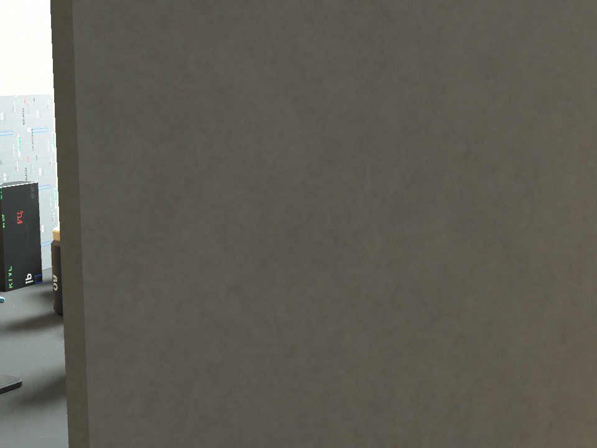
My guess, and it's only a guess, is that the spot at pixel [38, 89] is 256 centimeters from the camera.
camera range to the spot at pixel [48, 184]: 180 centimeters
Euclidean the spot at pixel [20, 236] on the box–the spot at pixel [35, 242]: 4 centimeters
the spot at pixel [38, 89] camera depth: 210 centimeters
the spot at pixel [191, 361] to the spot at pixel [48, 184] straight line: 116 centimeters
